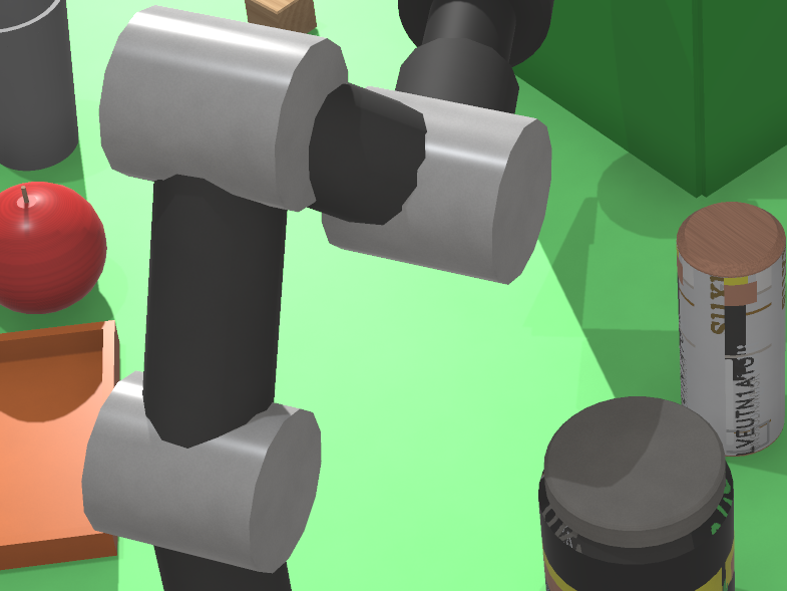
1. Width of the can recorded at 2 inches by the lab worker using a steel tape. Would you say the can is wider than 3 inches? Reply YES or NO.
NO
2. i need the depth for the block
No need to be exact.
62 inches
